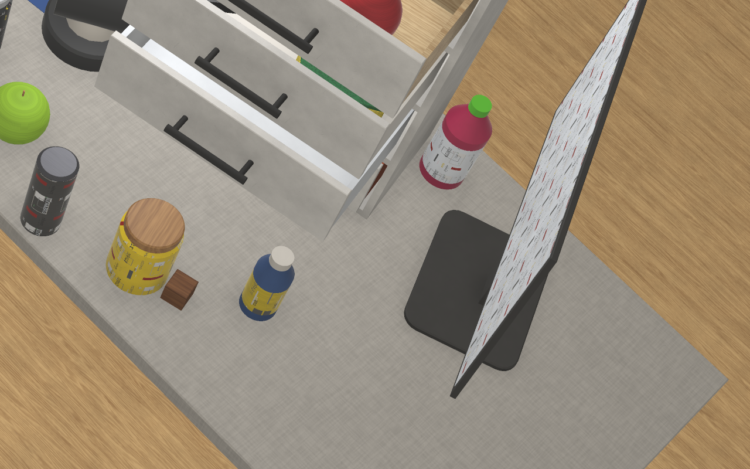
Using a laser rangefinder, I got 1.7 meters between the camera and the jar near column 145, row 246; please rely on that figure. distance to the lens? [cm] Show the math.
Distance = 170.0 cm (from the question)
Answer: 170.0 cm
